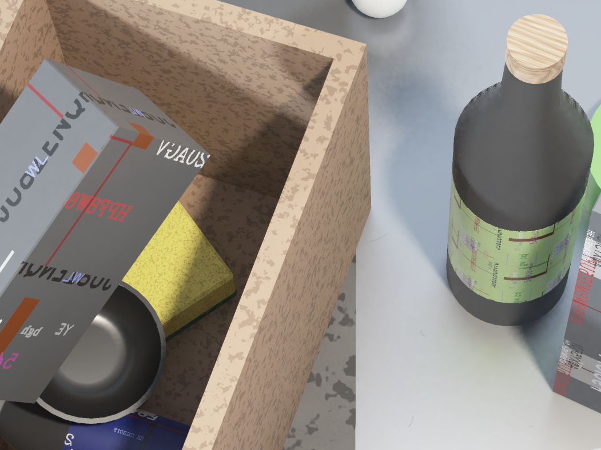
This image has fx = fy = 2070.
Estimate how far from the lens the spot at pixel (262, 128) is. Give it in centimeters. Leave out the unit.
121.9
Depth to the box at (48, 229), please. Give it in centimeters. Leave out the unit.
100.8
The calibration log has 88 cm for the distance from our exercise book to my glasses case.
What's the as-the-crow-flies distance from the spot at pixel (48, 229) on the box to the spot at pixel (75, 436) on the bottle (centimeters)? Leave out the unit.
22.4
